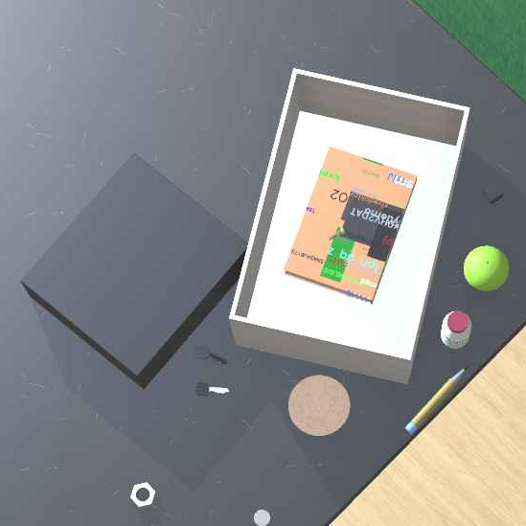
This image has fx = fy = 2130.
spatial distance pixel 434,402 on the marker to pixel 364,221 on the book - 0.9 feet
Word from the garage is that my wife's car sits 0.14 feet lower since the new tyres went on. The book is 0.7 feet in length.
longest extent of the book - 0.7 feet
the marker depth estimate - 10.6 feet
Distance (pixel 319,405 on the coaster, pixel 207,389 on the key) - 0.6 feet
